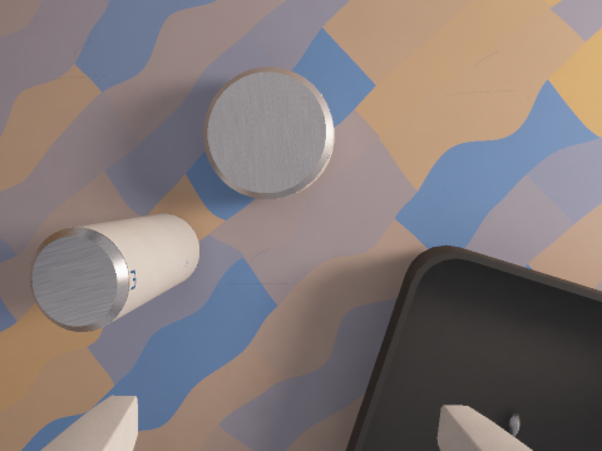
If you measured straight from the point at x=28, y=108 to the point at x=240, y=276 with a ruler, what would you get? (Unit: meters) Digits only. 0.203
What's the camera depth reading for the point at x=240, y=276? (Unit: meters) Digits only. 0.39
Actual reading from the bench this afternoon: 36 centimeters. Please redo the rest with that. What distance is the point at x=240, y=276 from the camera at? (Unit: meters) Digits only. 0.36
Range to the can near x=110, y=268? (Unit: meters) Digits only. 0.238
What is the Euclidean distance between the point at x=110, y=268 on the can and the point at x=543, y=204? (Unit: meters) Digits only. 0.256
